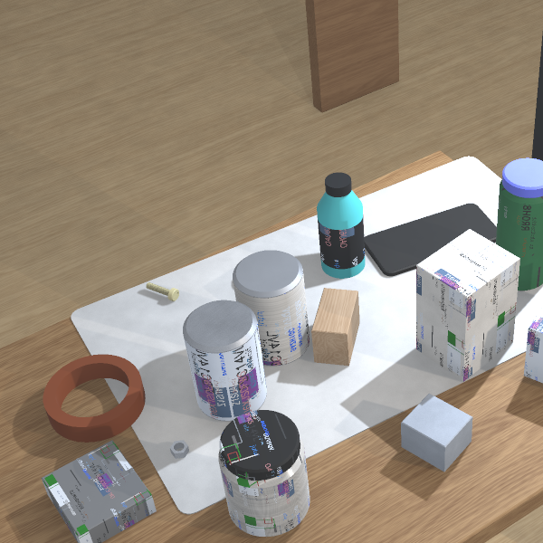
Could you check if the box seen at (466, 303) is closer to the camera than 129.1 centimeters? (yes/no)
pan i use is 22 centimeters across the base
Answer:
yes
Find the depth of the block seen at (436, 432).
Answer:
roughly 101.9 centimeters
